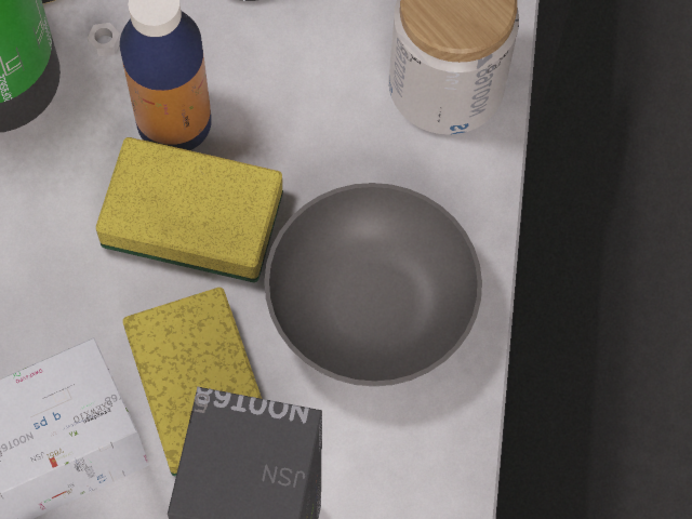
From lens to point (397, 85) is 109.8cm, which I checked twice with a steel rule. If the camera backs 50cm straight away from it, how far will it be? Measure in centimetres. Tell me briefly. That comes to 159.8cm.
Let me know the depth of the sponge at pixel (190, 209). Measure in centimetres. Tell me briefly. 106.7cm.
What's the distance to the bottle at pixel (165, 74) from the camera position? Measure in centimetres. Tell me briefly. Depth: 101.5cm.
